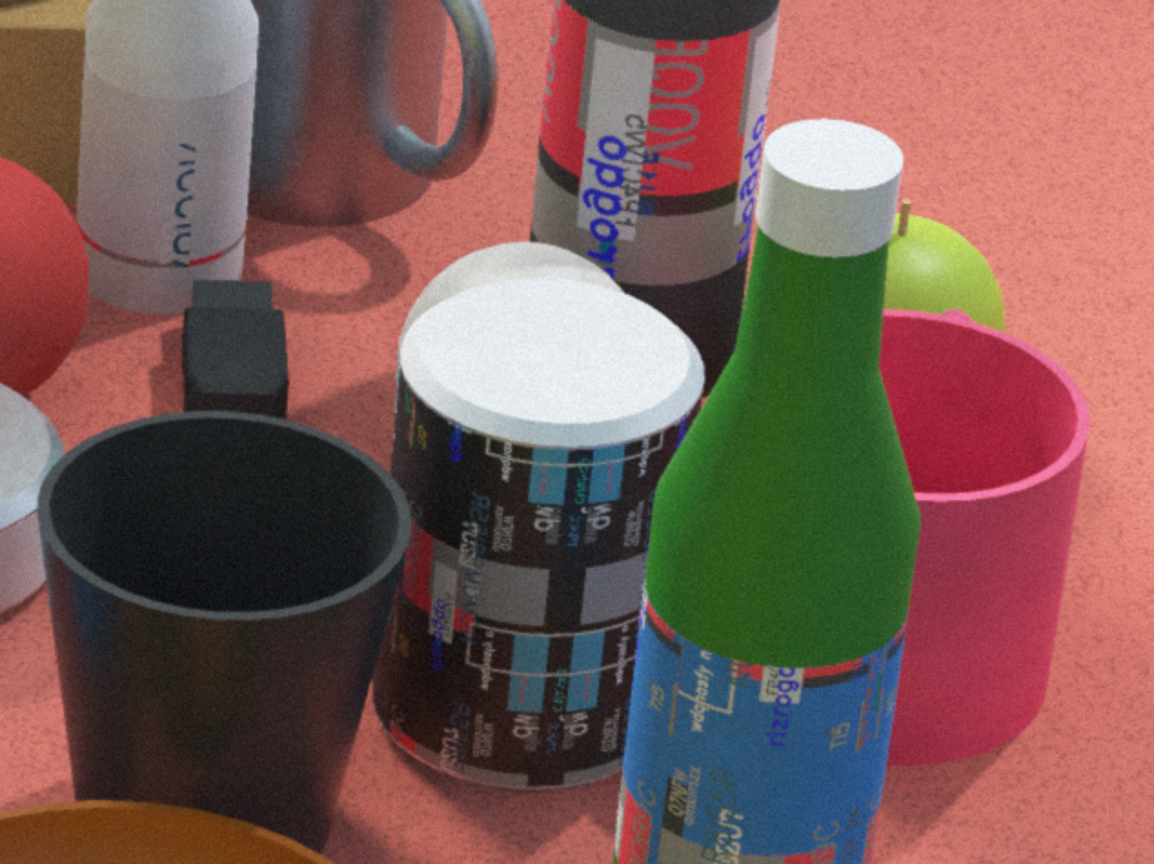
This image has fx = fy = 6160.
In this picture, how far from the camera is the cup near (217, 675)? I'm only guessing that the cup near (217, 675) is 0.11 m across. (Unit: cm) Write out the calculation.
Actual size ≈ 8.1 cm
Edges: (45, 581), (378, 653)
Apparent size = √((378 - 45)² + (653 - 581)²) = 341 px
Distance = focal length · actual size / apparent size = 6160 · 8.1 / 341 = 146.3 cm
